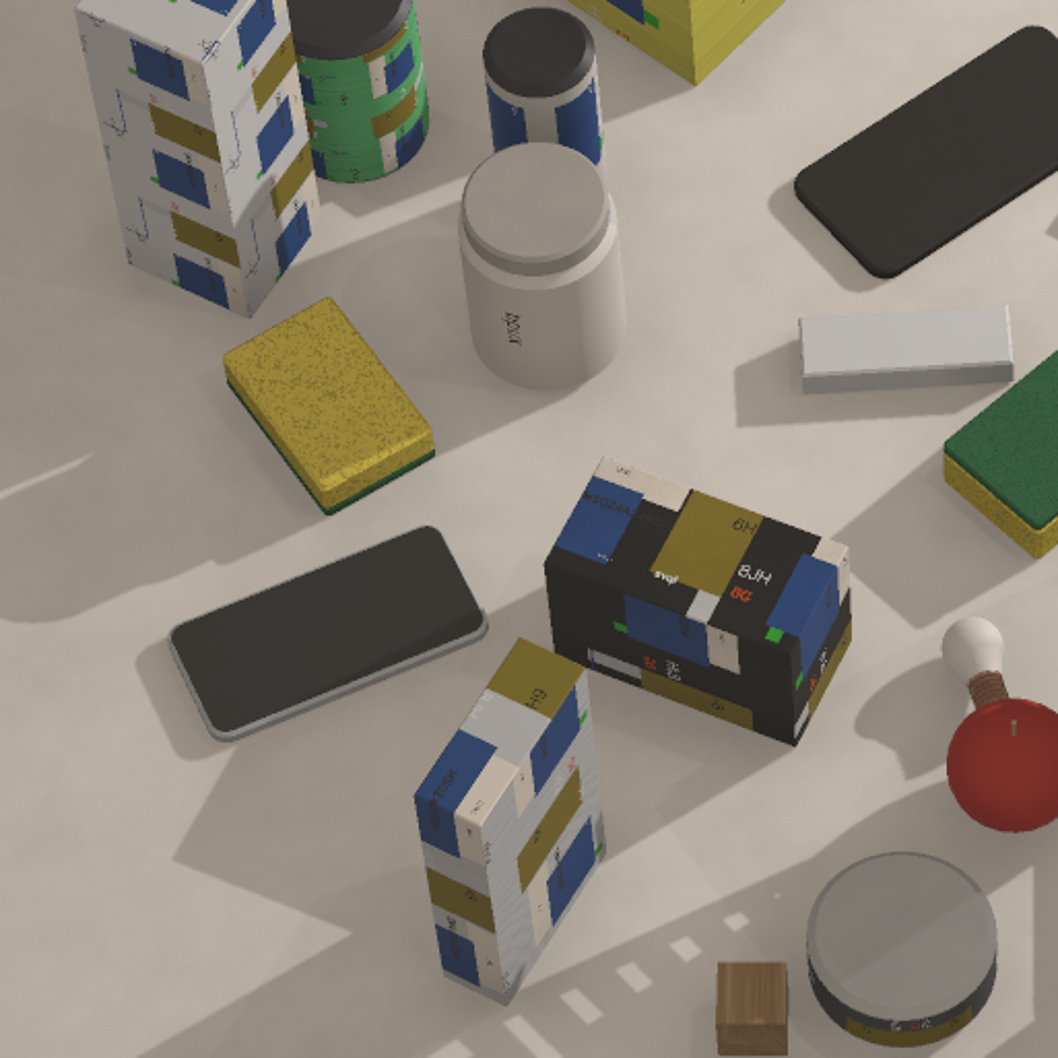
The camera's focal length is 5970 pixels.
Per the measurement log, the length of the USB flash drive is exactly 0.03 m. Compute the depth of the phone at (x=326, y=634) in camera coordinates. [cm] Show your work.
Physical size ≈ 14.0 cm
Edges: (188, 690), (465, 576)
Size in the image = √((465 − 188)² + (690 − 576)²) = 300 px
Depth = focal length × physical size ÷ size in the image = 5970 × 14.0 ÷ 300 = 278.6 cm
